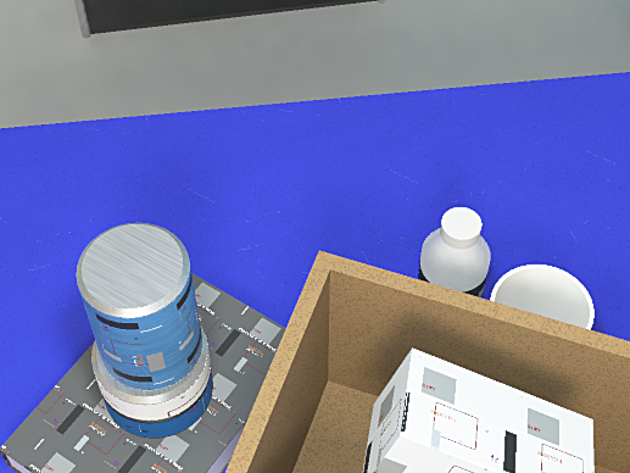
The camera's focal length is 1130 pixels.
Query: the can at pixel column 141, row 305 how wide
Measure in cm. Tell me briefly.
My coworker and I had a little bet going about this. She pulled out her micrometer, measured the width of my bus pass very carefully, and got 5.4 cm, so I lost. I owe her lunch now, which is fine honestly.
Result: Around 7cm, I'd say.
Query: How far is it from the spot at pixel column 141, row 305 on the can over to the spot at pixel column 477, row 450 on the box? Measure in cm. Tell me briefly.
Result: Close to 22.7cm.
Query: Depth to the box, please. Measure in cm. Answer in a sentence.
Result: The box sits about 66.8cm away.
